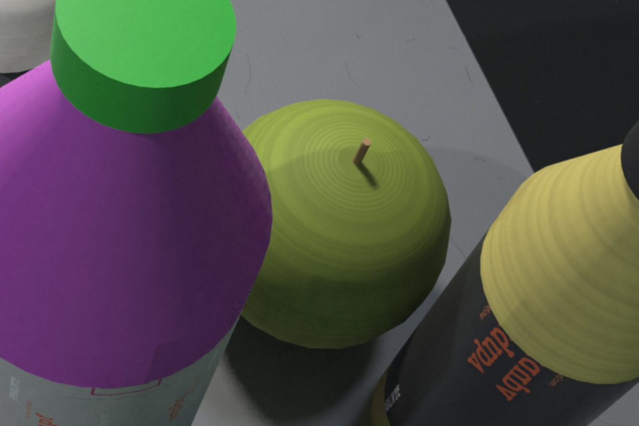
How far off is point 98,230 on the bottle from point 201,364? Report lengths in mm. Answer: 54
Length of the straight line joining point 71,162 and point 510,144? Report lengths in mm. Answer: 272
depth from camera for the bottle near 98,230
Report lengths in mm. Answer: 221
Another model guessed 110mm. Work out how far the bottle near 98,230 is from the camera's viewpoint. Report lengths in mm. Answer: 221
